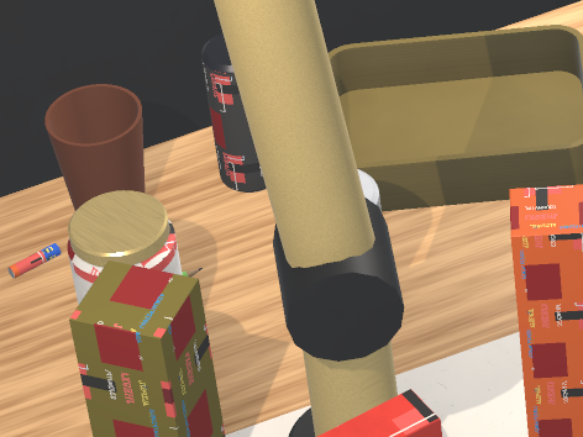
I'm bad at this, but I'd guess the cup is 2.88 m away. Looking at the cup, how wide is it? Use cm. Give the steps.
Depth ≈ 266.6 cm
Edges: (56, 154), (143, 132)
Apparent size = sqrt((143 - 56)^2 + (154 - 132)^2) = 90 px
Focal length ≈ 3360 px
Actual size = depth * apparent size / focal length = 266.6 * 90 / 3360 = 7.1 cm
